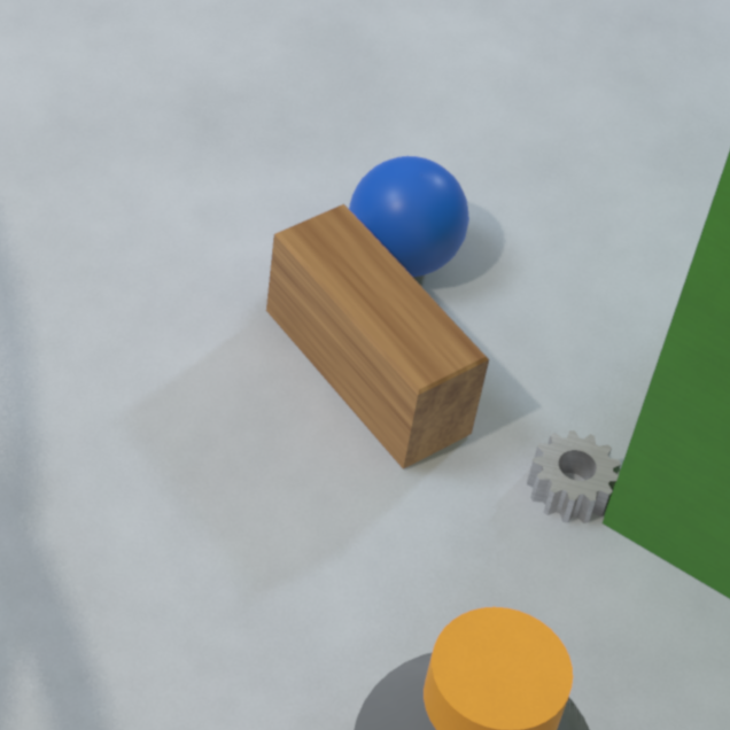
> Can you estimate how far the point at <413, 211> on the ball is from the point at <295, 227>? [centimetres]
4
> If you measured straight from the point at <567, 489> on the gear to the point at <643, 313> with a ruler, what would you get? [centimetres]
9.2
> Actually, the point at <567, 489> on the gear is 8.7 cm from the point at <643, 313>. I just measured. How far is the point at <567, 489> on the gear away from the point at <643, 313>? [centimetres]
8.7
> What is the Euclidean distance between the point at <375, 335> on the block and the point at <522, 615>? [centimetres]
16.7
